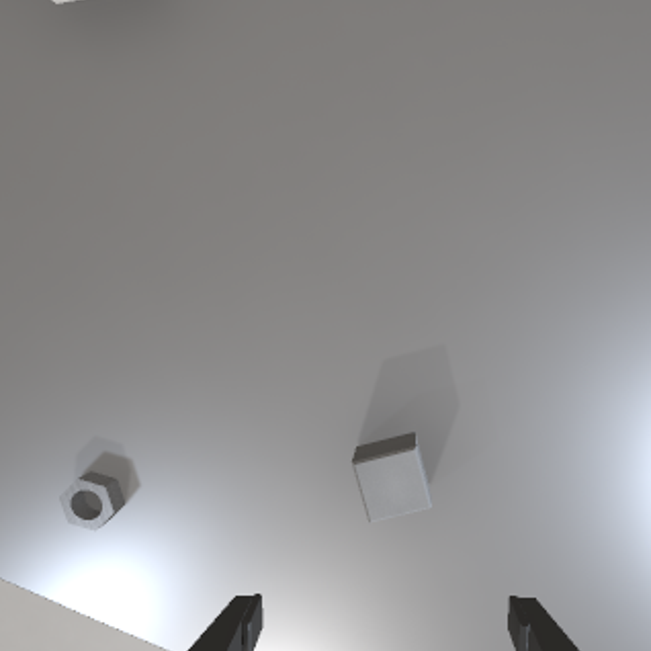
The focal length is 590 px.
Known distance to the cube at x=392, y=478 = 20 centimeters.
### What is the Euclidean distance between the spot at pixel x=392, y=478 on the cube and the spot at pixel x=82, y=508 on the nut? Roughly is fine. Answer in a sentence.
It comes to 12 centimeters.

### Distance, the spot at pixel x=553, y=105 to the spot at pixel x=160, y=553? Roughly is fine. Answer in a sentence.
I get 23 centimeters.

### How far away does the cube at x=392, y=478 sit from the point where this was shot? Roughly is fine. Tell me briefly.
Depth: 20 centimeters.

